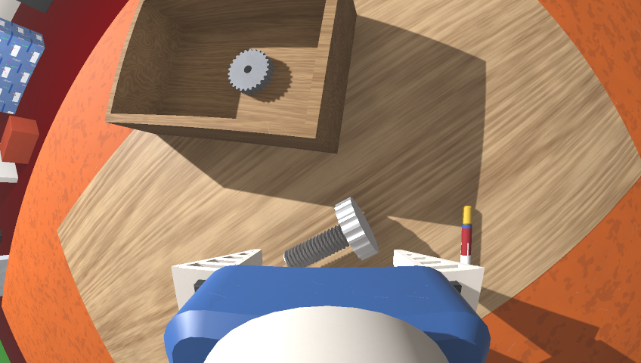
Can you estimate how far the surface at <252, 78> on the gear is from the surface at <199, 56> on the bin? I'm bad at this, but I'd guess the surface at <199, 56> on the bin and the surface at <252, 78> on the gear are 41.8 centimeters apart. roughly 7.1 centimeters
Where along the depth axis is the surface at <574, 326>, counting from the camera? roughly 15.7 centimeters
